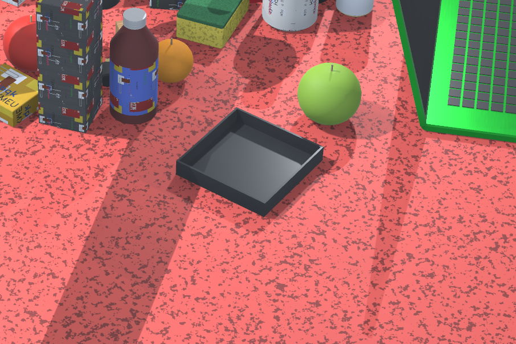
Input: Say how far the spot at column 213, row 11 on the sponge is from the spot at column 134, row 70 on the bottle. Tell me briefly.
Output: 0.23 m
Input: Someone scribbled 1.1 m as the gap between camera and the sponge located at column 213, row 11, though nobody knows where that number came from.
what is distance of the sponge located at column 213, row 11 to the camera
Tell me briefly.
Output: Somewhere near 2.61 m.
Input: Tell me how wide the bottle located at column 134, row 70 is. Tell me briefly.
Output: Roughly 0.06 m.
